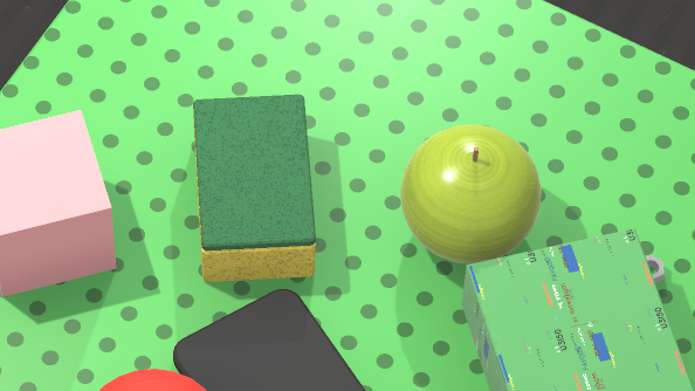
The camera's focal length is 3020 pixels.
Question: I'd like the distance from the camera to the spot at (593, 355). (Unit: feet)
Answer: 4.8ft

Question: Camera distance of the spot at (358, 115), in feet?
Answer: 5.2ft

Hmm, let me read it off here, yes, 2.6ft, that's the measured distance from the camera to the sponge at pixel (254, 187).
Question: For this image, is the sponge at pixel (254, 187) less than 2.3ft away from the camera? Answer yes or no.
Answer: no

